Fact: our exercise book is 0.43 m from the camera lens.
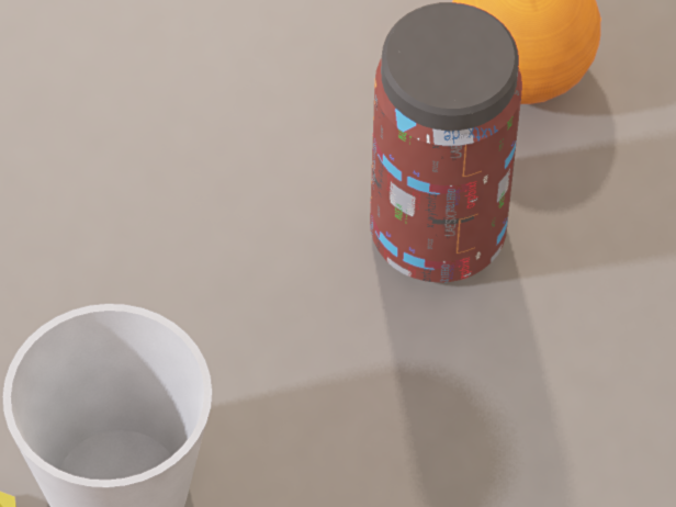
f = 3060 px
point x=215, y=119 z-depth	1.37 m
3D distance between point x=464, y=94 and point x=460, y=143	0.02 m
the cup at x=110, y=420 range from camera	1.28 m
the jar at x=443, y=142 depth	1.23 m
